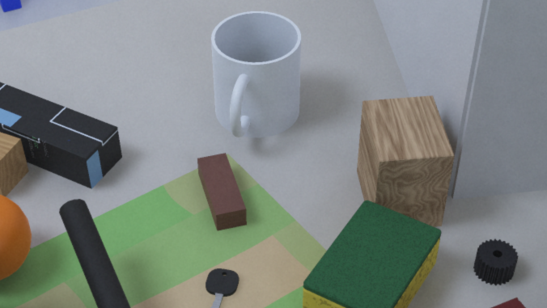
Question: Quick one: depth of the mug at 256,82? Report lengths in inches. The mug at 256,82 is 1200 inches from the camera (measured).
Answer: About 33.8 inches, going by the photo. Is 1200 inches a typo?

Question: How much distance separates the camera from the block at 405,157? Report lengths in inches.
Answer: approx. 29.9 inches

